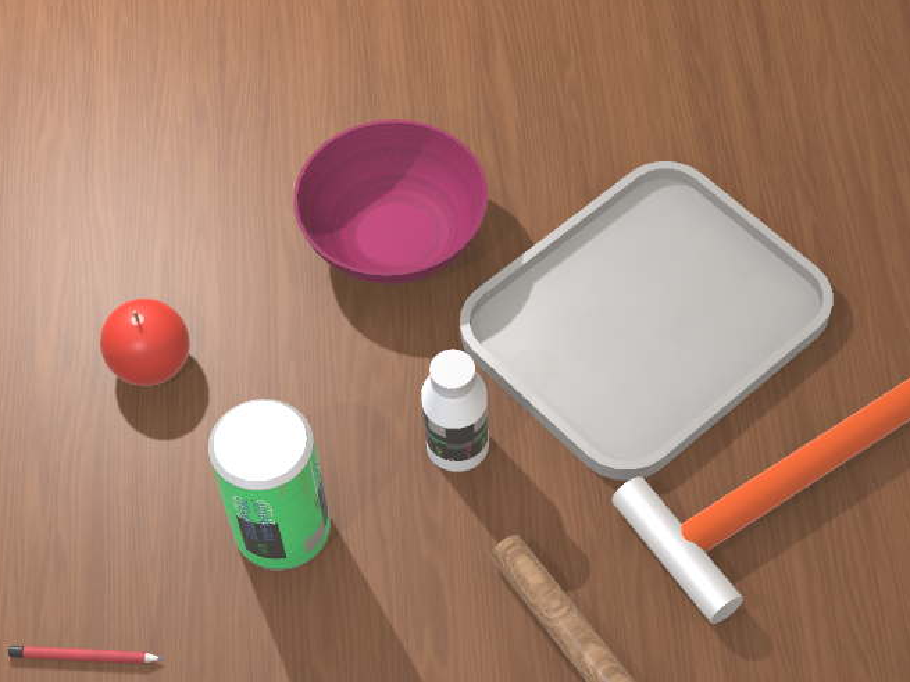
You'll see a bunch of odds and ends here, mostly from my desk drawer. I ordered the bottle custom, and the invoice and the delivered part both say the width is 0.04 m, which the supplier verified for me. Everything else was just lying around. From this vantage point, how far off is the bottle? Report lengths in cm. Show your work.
True size = 4.0 cm (from the question)
Edges: (423, 412), (487, 409)
Size in the image = √((487 − 423)² + (412 − 409)²) = 64 px
Focal length ≈ 1840 px
Depth = focal length × true size ÷ size in the image = 1840 × 4.0 ÷ 64 = 115.0 cm
